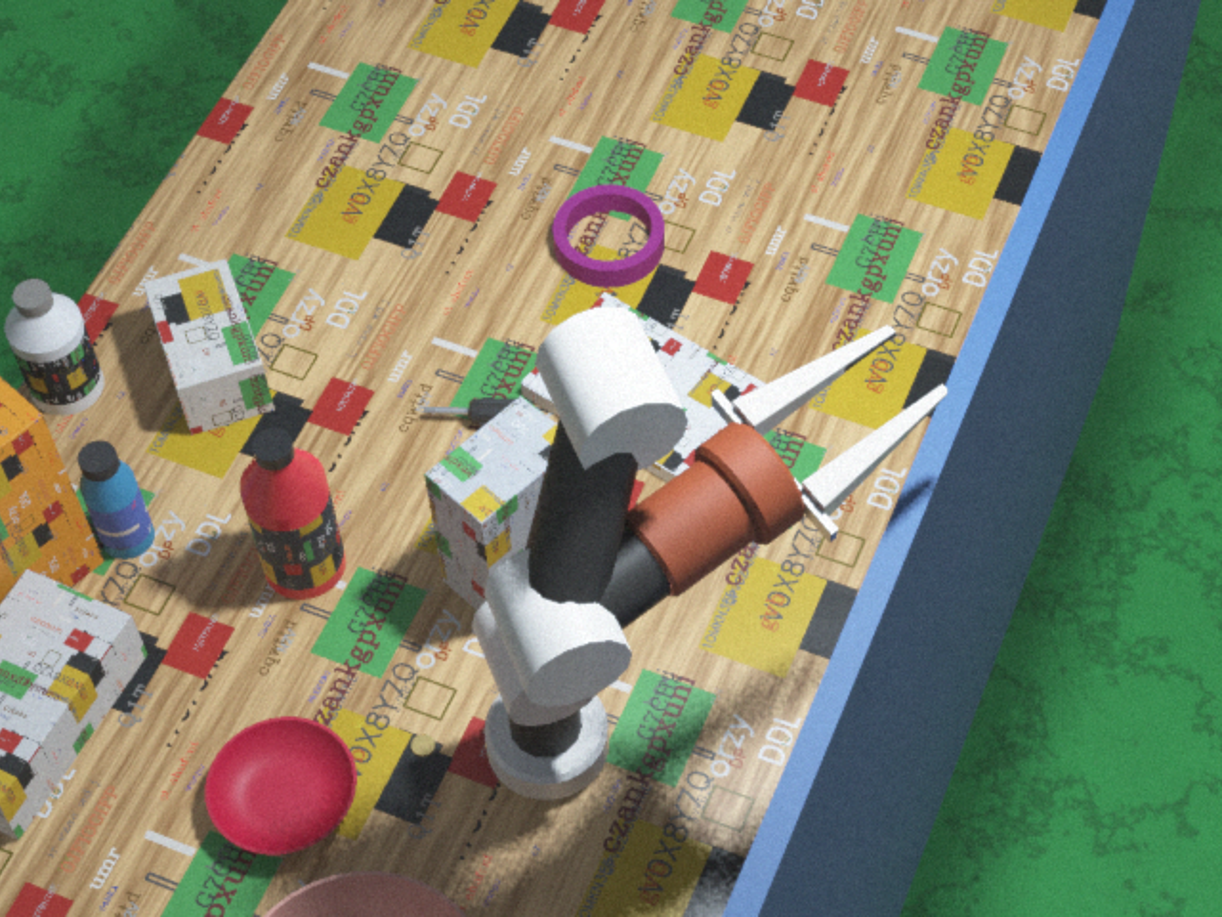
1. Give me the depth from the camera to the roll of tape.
197 centimeters
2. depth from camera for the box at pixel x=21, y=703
170 centimeters
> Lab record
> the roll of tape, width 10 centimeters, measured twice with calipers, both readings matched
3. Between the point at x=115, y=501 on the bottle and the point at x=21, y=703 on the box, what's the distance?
18 centimeters
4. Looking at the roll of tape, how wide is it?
10 centimeters
